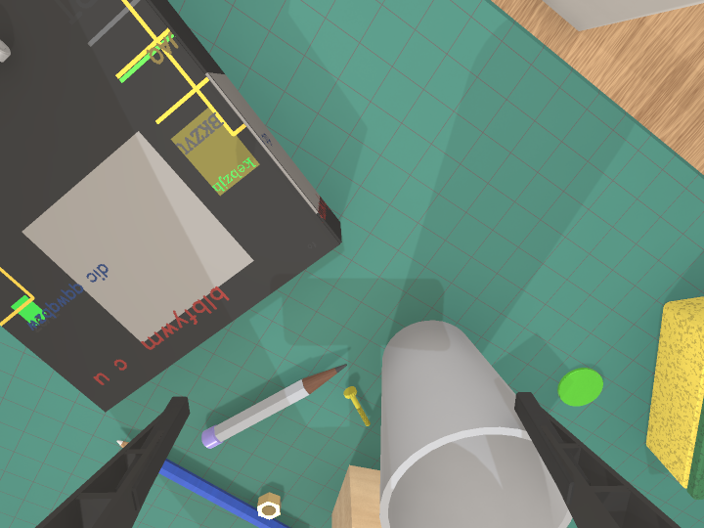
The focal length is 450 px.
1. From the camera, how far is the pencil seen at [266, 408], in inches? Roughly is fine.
9 inches
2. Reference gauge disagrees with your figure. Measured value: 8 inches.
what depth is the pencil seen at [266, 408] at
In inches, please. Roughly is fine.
8 inches
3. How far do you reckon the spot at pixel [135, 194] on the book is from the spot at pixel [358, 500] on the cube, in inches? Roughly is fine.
6 inches
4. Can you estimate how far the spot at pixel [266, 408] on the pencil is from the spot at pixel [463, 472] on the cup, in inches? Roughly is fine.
3 inches
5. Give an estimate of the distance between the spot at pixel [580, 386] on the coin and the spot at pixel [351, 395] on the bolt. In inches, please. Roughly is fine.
4 inches
